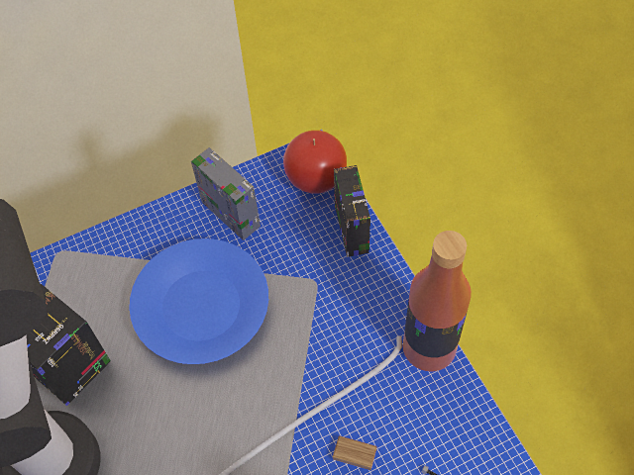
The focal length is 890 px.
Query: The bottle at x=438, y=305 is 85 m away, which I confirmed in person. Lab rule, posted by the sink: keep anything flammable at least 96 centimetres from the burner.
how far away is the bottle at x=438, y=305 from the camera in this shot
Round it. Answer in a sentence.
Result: 85 m can't be right. It looks like about 85 centimetres.
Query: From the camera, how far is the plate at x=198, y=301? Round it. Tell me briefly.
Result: 103 centimetres, roughly.
